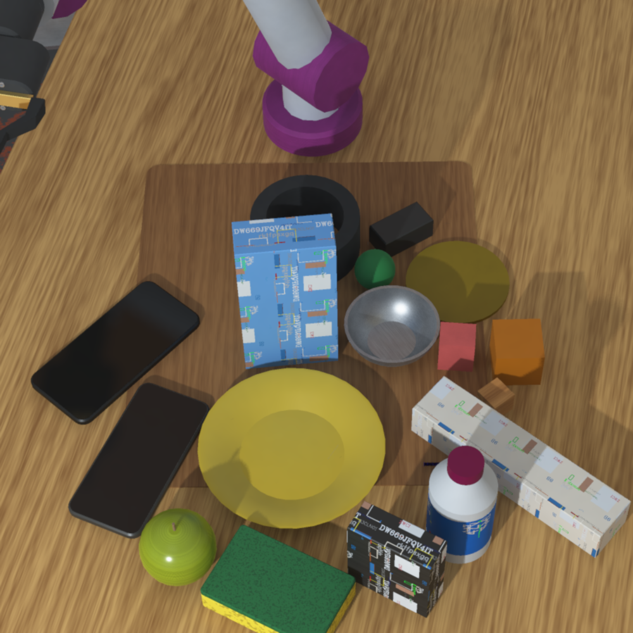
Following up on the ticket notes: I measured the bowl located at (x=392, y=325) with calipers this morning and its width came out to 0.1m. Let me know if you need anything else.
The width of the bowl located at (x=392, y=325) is 0.1m.
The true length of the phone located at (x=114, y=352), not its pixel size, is 0.2m.
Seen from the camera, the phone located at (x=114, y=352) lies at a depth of 1.7m.
